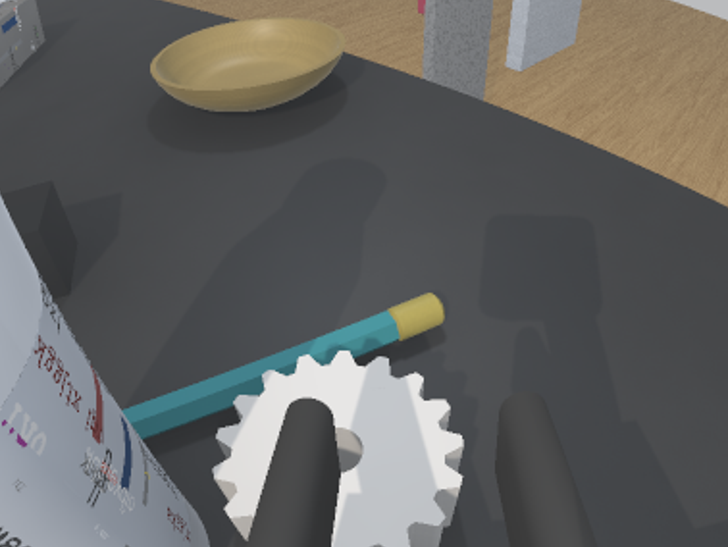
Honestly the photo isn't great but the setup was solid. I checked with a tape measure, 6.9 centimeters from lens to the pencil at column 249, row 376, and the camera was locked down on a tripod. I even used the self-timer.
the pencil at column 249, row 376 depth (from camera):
6.9 centimeters
